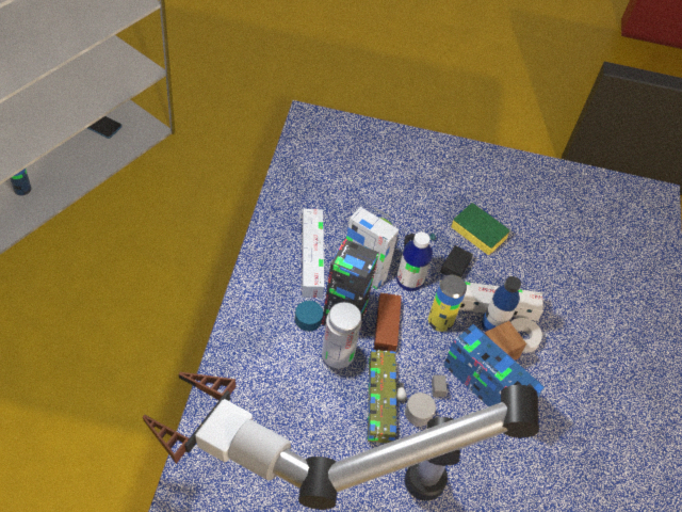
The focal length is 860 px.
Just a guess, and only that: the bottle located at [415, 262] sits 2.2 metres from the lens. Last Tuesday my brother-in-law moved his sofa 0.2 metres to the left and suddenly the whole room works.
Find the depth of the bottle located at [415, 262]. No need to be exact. approximately 1.7 metres
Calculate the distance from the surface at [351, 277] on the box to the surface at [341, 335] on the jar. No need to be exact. approximately 0.1 metres
